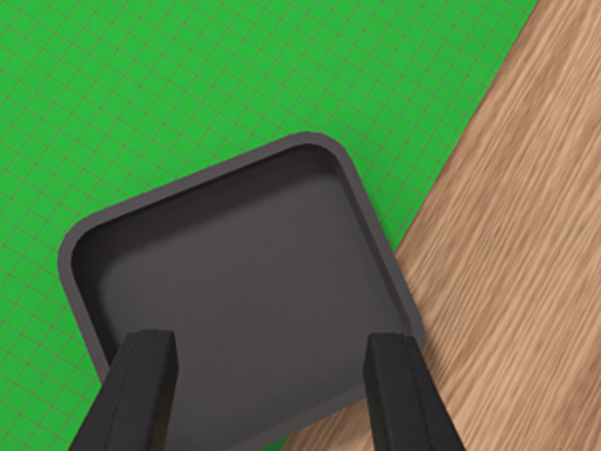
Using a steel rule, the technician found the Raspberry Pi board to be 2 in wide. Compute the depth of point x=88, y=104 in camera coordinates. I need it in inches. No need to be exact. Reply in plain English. Point x=88, y=104 sits 9 in from the camera.
